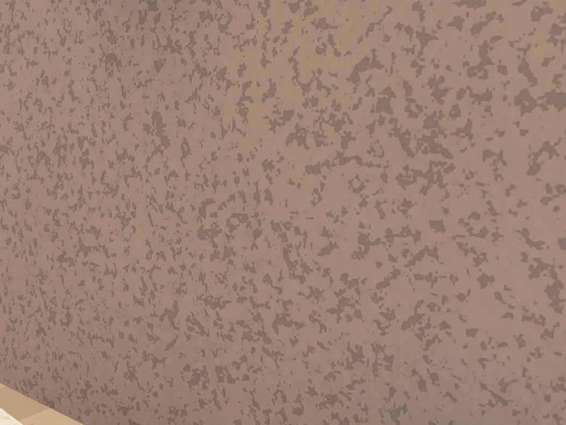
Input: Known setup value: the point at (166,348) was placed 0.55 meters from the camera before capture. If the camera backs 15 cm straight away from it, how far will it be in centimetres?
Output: 70 cm
